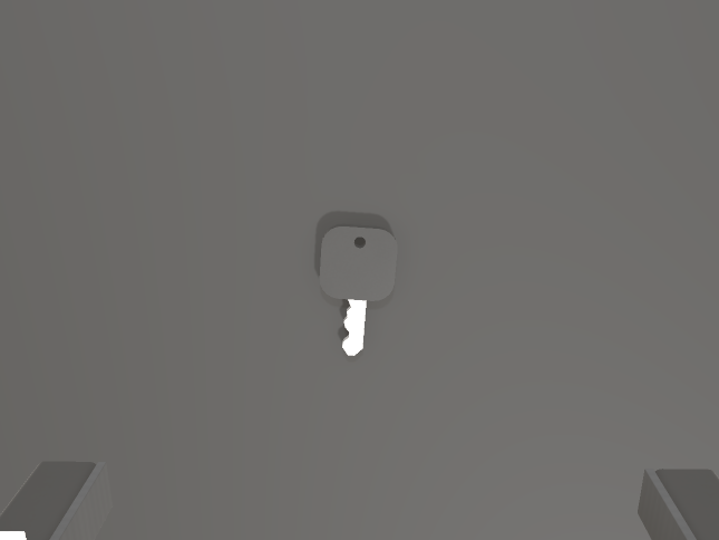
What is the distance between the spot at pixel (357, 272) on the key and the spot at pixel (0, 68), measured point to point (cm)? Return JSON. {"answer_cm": 13.4}
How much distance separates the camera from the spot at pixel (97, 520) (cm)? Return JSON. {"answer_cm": 12.7}
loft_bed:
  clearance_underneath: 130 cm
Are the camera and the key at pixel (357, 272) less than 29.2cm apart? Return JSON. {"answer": true}
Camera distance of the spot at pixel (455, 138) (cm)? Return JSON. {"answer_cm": 22.9}
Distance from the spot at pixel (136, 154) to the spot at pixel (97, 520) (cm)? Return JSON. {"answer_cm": 13.6}
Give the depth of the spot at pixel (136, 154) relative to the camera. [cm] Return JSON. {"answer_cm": 23}
